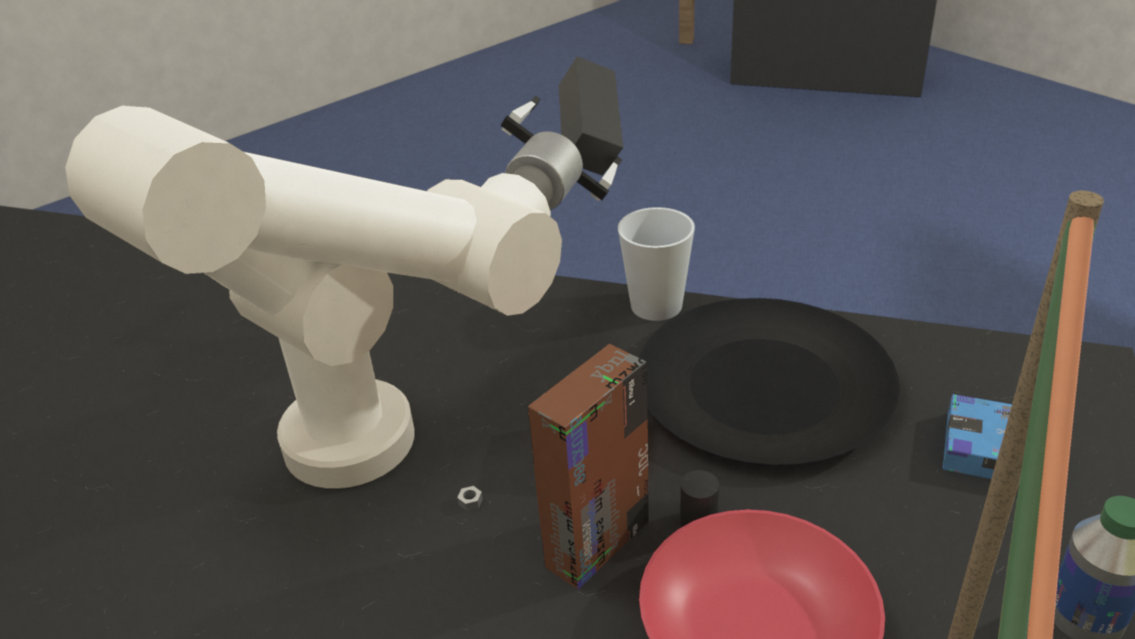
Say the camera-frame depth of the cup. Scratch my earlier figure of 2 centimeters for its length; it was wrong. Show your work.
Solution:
Actual size ~ 12.3 cm
Opposite edges: (641, 317), (659, 208)
Size in pixels = sqrt((659 - 641)**2 + (317 - 208)**2) = 110 px
Focal length ~ 1000 px
Depth = focal length * actual size / size in pixels = 1000 * 12.3 / 110 = 111.8 cm
